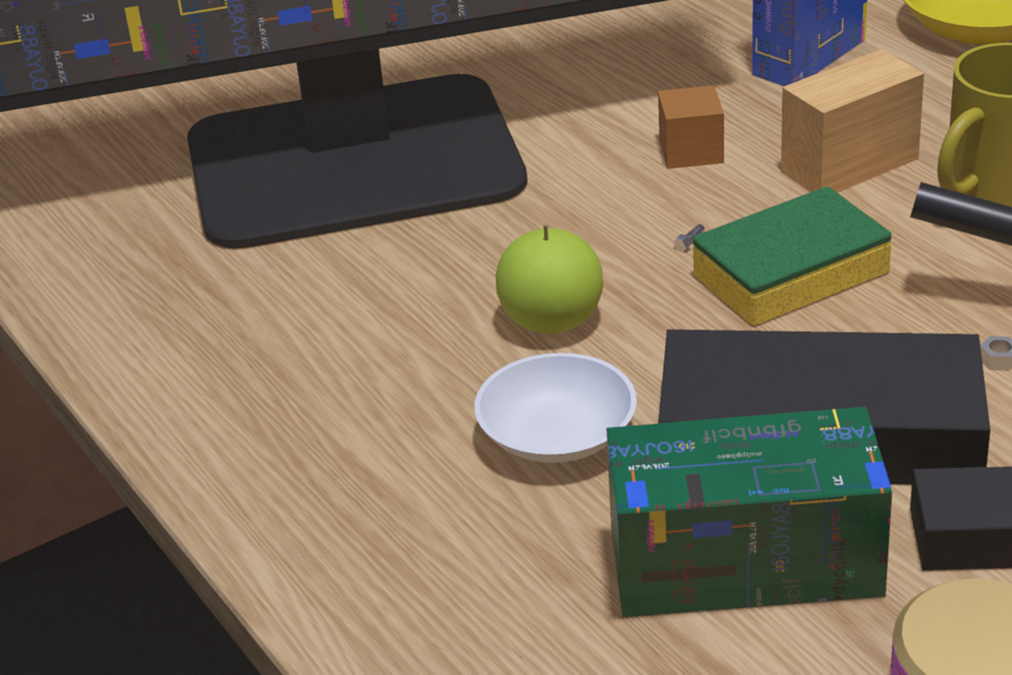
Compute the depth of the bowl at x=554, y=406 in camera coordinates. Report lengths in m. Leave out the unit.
1.117
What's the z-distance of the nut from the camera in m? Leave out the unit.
1.118
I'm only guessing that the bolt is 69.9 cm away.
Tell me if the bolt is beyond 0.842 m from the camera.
Yes.
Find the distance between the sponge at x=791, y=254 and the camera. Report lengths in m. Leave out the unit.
1.177
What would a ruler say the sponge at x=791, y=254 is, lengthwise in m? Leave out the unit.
0.112
